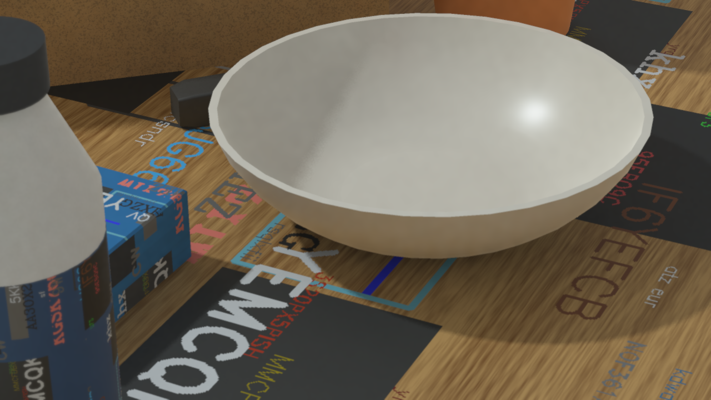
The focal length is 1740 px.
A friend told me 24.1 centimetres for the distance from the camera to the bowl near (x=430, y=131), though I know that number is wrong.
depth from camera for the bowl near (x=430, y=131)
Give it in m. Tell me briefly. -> It's roughly 0.657 metres from the lens.
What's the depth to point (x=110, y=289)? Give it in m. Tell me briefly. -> I'd estimate 0.46 metres.
